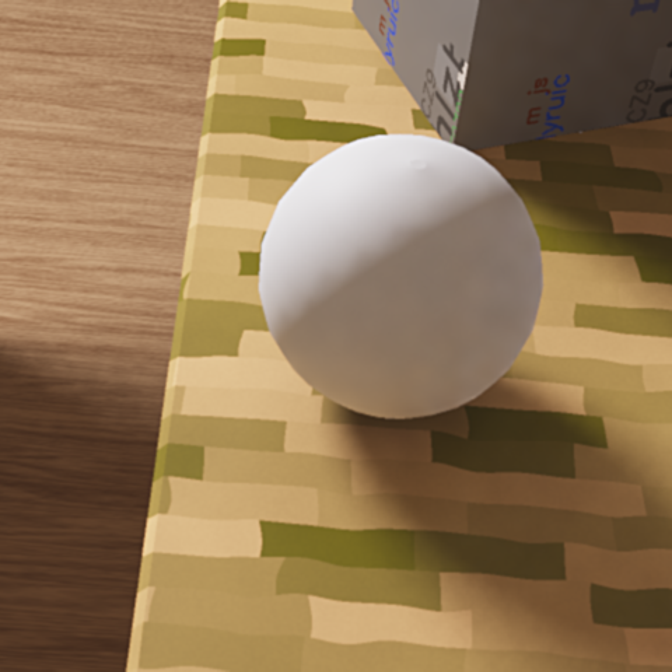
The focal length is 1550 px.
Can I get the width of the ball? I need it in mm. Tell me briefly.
54 millimeters or so.

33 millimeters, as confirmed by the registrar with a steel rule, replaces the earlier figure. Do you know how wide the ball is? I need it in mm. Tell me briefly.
33 millimeters wide.

